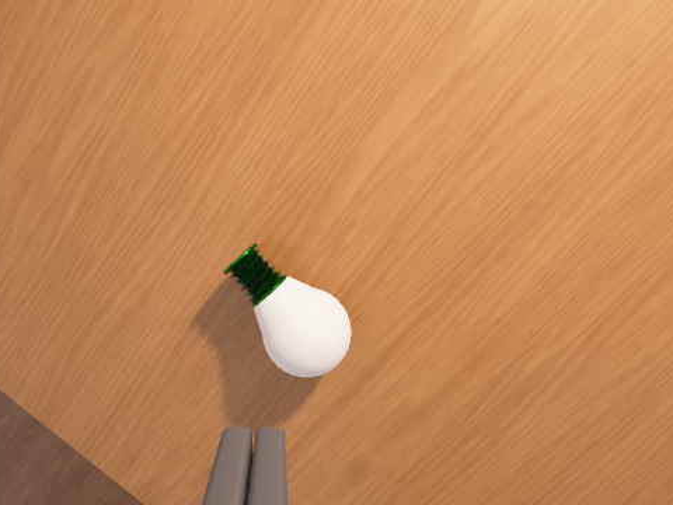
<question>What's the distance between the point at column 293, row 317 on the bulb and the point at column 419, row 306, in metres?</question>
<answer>0.08 m</answer>
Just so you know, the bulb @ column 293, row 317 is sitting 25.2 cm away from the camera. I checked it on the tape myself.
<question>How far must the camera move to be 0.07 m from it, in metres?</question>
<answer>0.182 m</answer>
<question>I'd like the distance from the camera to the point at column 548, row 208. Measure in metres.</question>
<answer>0.272 m</answer>
